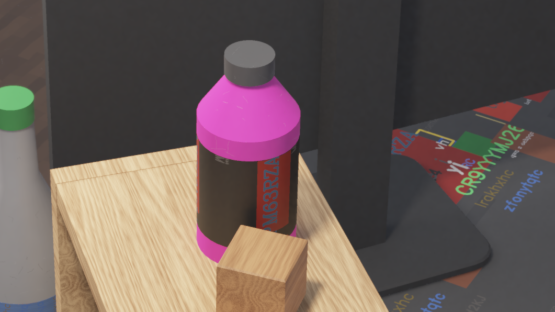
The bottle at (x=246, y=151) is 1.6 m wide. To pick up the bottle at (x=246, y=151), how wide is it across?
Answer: 1.6 m can't be right. It looks like about 0.06 m.
